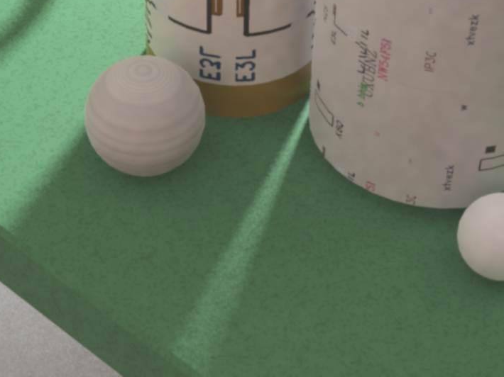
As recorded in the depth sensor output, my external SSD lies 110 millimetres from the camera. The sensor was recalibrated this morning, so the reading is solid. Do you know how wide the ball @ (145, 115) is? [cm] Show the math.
Depth ≈ 45.1 cm
Edges: (84, 115), (204, 115)
Size in pixels = 204 - 84 = 120 px
Focal length ≈ 1390 px
True size = depth × size in pixels / focal length = 45.1 × 120 / 1390 = 3.9 cm
